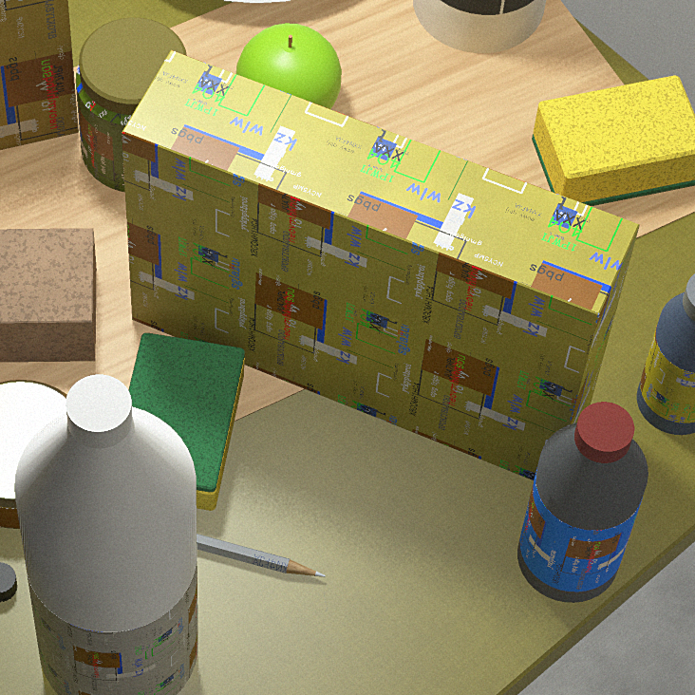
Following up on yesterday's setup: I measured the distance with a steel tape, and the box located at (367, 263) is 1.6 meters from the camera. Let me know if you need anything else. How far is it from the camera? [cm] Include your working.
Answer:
Distance ≈ 160.0 cm (from the question)
Answer: 160.0 cm
